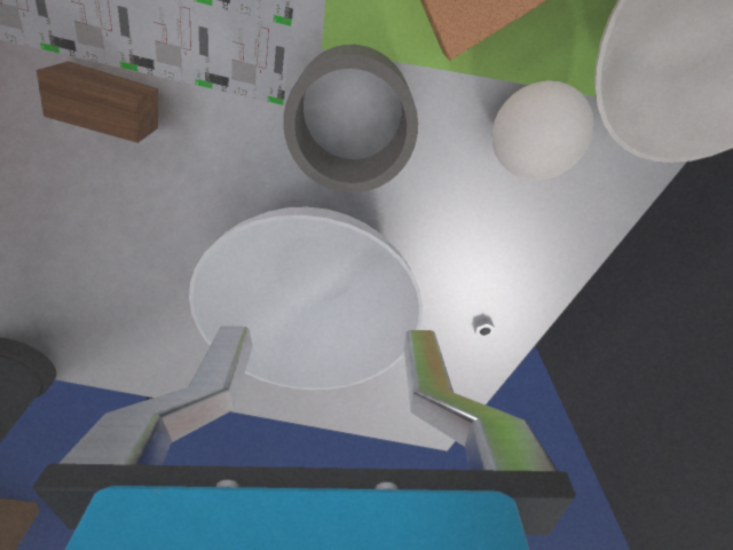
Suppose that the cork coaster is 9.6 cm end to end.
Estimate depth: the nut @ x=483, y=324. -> ~43.4 cm
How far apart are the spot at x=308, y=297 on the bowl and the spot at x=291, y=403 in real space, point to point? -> ~19.1 cm
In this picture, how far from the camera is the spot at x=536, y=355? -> ~161.8 cm
